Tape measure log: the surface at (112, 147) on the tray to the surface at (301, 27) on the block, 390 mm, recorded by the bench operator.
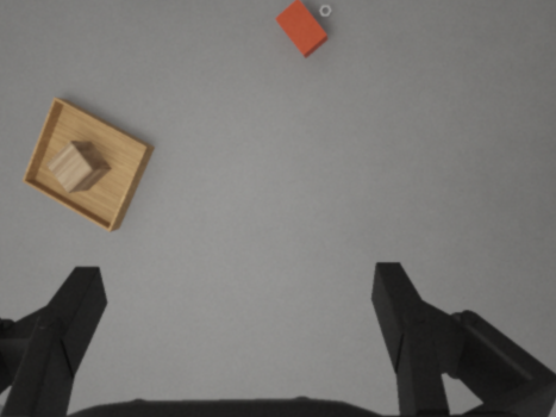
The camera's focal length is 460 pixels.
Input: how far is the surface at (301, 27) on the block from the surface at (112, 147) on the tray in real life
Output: 390 mm.
